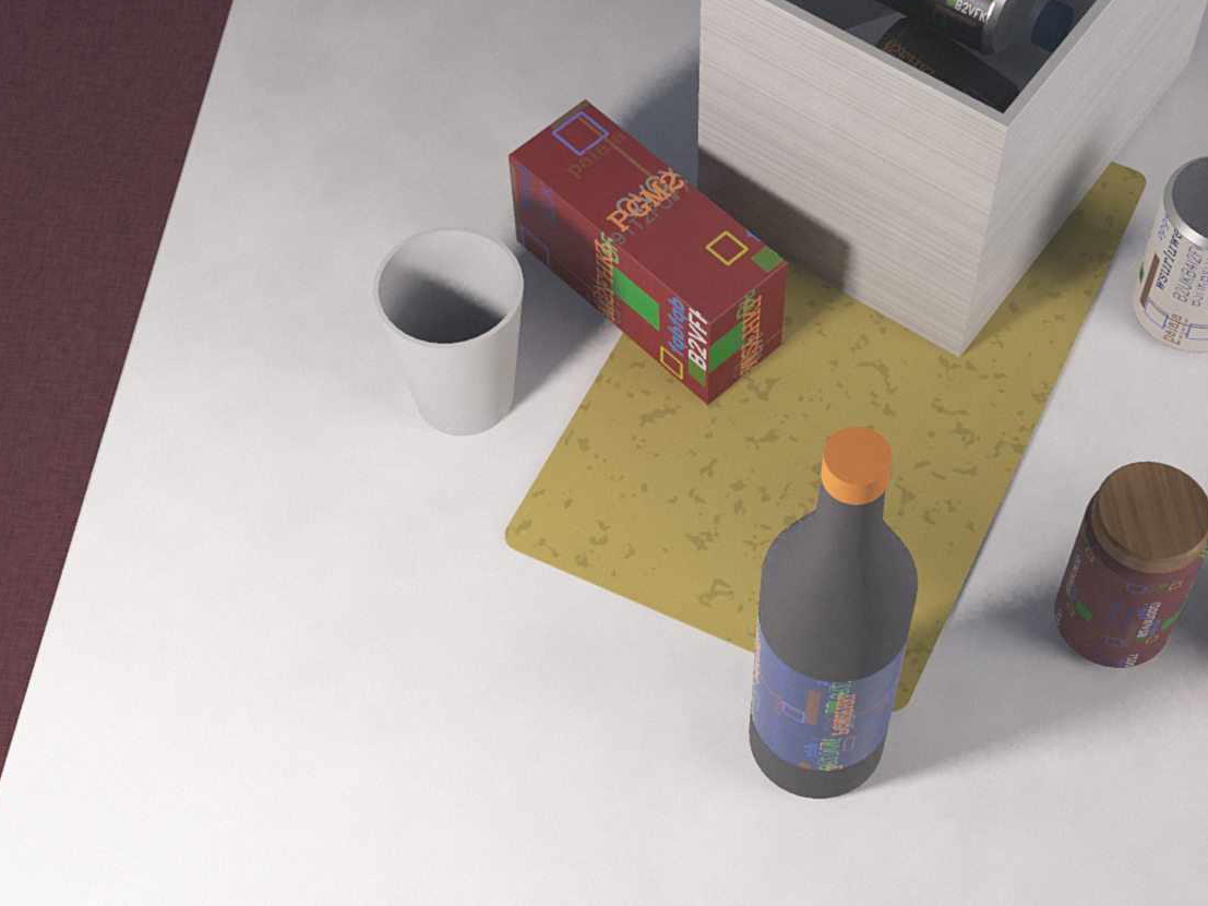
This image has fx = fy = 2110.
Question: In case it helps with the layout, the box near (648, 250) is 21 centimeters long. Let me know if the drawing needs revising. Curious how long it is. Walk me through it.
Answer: Real size = 21.0 cm (your figure)
Answer: 21.0 cm
